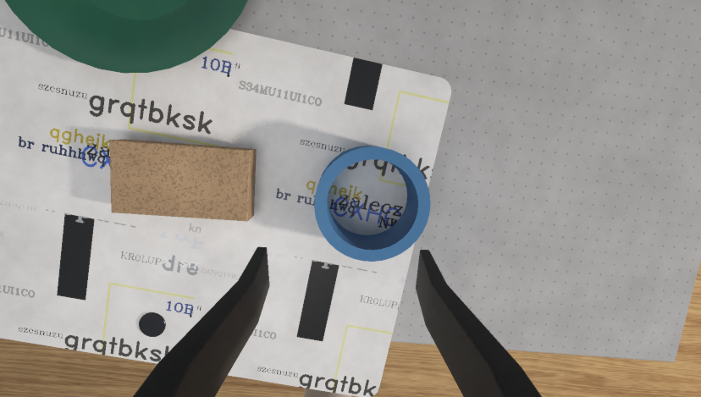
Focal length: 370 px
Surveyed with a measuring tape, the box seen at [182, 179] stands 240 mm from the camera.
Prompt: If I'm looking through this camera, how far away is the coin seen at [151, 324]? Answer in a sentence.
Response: It's 274 mm away.

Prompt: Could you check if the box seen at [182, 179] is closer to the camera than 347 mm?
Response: Yes

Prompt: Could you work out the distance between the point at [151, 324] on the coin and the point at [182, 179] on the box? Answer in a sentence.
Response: I get 117 mm.

